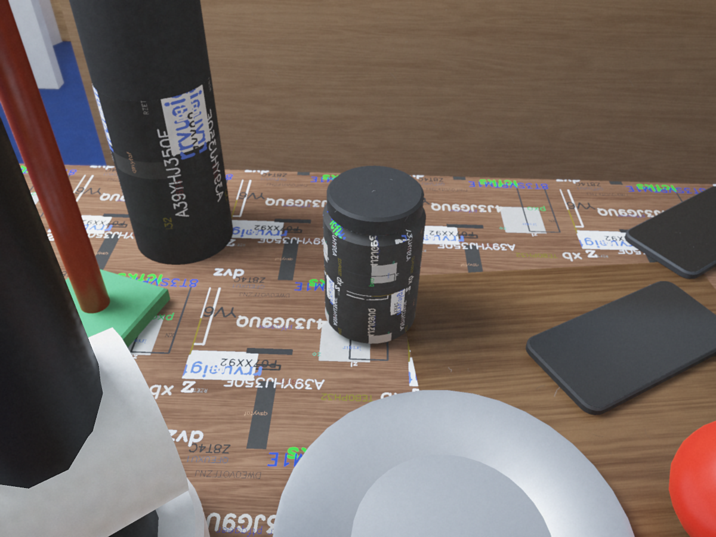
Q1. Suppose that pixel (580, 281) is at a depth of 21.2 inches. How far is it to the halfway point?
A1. 10.6 inches

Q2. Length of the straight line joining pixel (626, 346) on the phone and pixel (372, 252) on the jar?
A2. 8.4 inches

